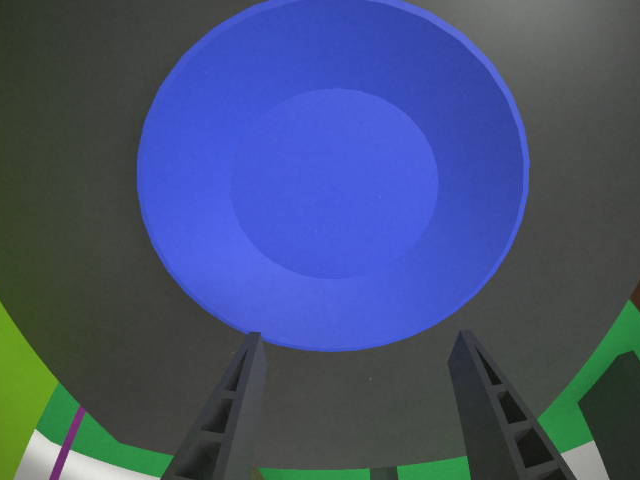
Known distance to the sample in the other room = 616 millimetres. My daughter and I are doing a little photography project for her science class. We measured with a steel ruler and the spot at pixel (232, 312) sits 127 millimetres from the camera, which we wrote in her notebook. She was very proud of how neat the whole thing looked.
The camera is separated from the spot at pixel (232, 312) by 127 millimetres.
